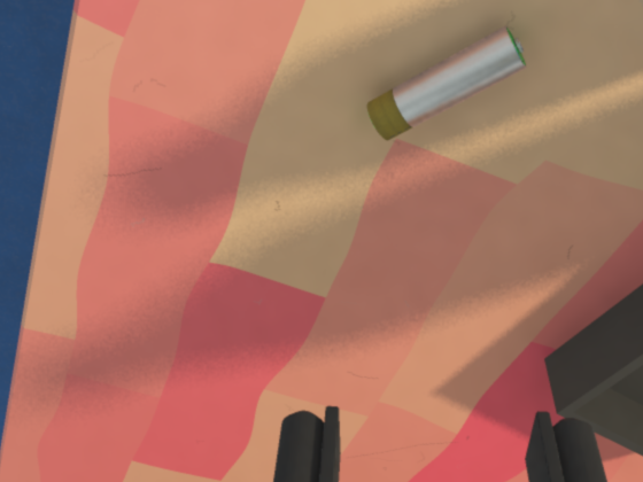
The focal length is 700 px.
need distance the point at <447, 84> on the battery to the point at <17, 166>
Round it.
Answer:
My estimate is 97 centimetres.
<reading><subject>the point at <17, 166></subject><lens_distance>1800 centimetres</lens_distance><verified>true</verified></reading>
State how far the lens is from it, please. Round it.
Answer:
I think there's been a mix-up: it looks like 105 centimetres, not 1800 centimetres.
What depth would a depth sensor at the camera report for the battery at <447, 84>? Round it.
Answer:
Roughly 21 centimetres from the viewpoint.
